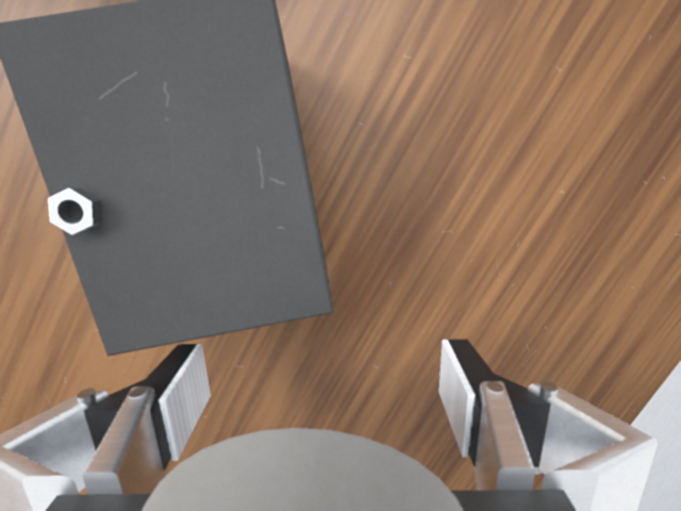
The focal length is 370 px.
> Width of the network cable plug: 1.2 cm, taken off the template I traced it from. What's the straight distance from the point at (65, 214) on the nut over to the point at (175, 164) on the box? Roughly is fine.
My estimate is 3 cm.
